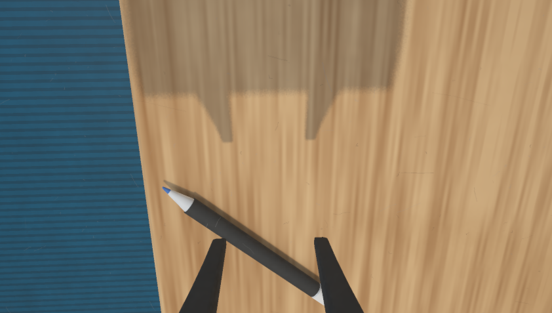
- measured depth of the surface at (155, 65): 8 inches
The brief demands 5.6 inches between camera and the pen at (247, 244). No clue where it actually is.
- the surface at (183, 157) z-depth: 8.7 inches
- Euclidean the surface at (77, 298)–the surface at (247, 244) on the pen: 39.4 inches
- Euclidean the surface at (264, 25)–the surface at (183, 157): 3 inches
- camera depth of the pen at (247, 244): 9.2 inches
